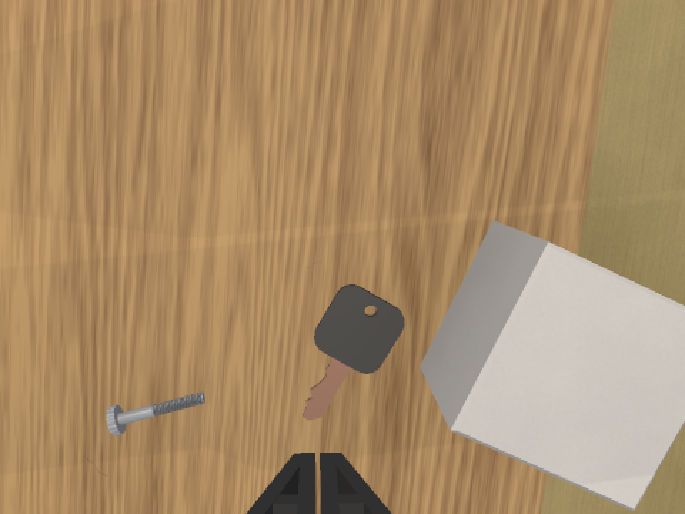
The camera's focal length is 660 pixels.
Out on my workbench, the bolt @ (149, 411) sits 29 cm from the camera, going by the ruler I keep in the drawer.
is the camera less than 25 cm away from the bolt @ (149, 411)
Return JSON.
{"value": false}
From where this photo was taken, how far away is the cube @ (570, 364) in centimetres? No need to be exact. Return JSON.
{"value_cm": 23}
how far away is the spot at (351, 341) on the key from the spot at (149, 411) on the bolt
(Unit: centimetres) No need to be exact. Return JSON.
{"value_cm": 9}
